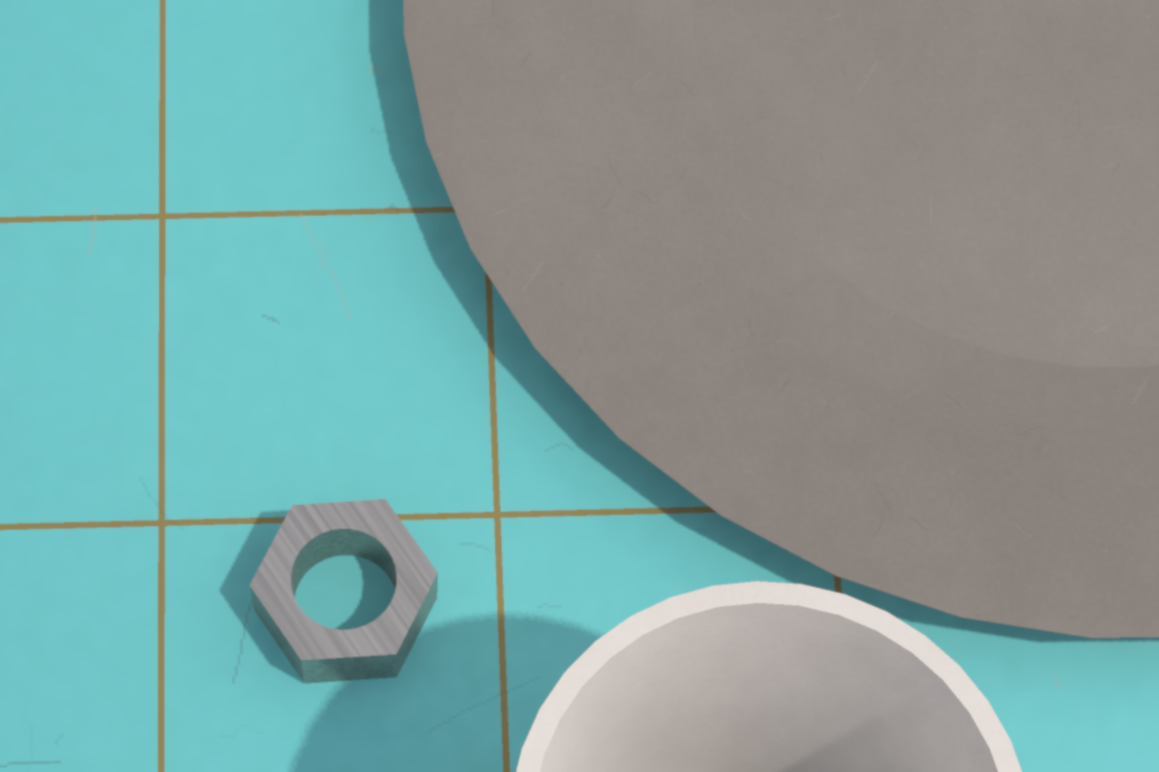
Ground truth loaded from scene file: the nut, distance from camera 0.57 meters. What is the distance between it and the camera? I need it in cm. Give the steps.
Distance ≈ 57.0 cm (from the question)
There's nothing to calculate: the depth is 57.0 cm.
